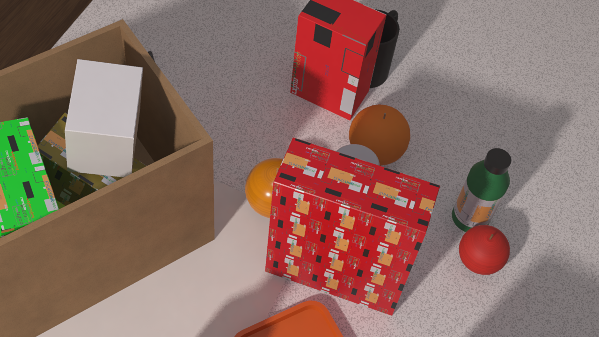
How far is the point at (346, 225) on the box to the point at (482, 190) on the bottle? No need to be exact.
0.22 m
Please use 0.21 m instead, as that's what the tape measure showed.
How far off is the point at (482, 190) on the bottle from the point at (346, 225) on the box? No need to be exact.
0.21 m
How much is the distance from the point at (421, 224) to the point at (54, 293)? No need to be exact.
0.4 m
